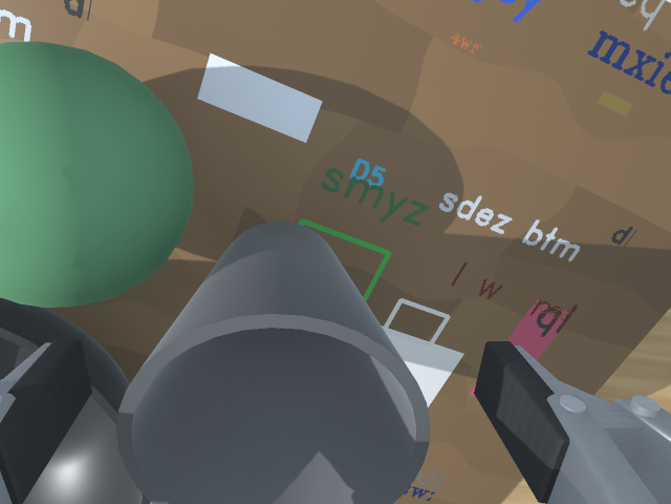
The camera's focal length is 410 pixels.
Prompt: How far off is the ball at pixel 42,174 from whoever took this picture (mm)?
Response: Its depth is about 74 mm.

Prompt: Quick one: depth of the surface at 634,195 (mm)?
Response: Somewhere near 162 mm.

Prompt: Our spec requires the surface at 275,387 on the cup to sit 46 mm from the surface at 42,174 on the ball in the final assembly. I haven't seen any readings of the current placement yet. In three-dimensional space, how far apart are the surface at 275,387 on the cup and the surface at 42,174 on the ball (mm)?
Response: Around 95 mm, point to point.

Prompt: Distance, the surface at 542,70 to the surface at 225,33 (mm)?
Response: It's about 102 mm.

